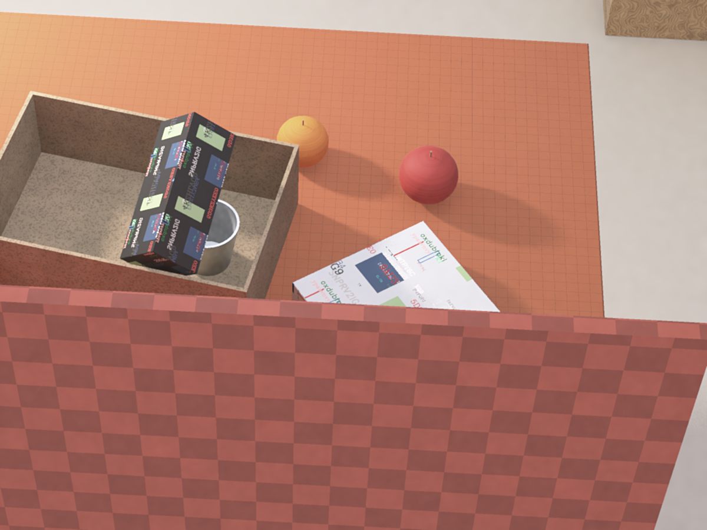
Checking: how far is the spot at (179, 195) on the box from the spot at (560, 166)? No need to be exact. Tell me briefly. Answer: Somewhere around 0.6 m.
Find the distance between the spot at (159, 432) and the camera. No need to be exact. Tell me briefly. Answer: Around 1.9 m.
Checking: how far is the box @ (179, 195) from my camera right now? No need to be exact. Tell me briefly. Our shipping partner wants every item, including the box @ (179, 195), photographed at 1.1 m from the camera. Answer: Somewhere near 2.3 m.
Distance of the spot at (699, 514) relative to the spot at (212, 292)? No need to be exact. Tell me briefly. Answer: Close to 1.3 m.
